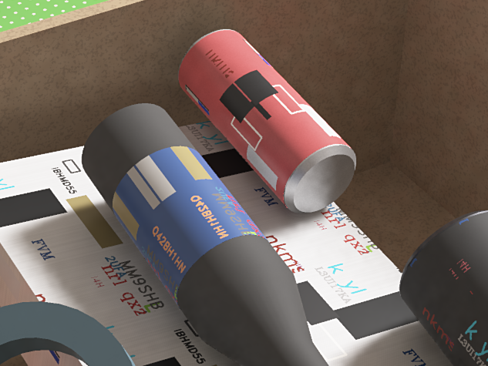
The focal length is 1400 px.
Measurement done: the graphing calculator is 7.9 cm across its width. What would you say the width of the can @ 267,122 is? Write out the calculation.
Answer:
Depth ≈ 87.4 cm
Edge pixels: (236, 149), (295, 91)
Size in pixels = √((295 - 236)² + (149 - 91)²) = 83 px
Actual size = depth × size in pixels / focal length = 87.4 × 83 / 1400 = 5.2 cm
